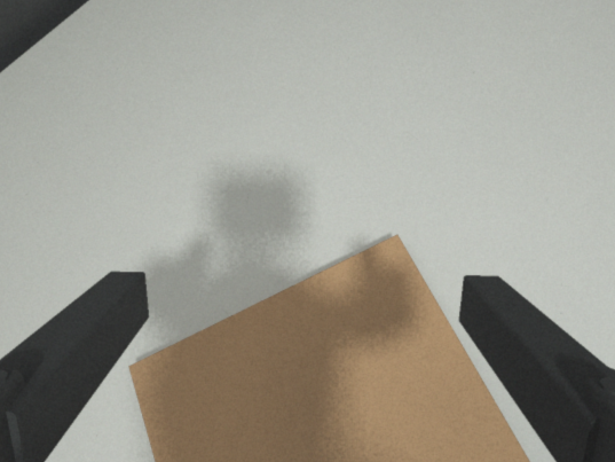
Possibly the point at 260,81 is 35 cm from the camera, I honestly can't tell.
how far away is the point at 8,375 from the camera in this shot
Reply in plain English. That's 7 cm.
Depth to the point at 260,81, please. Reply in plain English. Maybe 44.2 cm.
